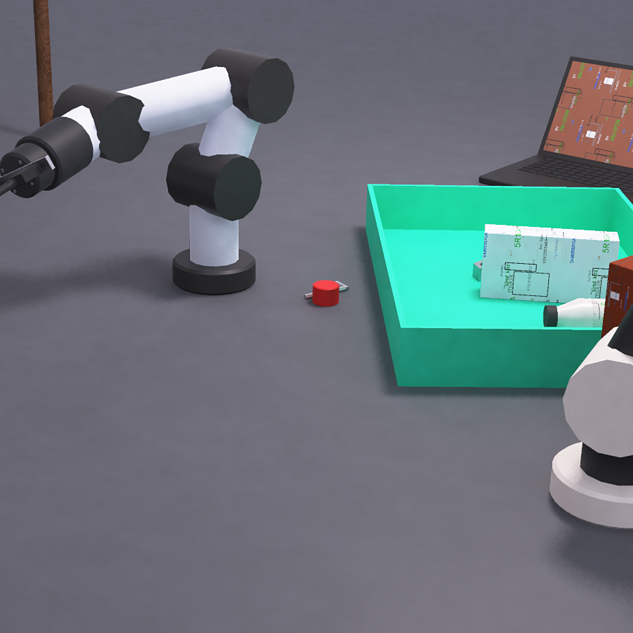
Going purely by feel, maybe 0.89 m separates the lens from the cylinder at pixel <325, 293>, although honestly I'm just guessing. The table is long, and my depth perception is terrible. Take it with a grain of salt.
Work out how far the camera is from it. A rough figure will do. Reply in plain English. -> Somewhere near 1.82 m.
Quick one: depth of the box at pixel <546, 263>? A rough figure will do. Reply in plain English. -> I'd say 1.84 m.
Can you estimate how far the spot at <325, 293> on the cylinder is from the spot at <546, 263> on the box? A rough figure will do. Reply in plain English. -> Around 0.3 m, point to point.
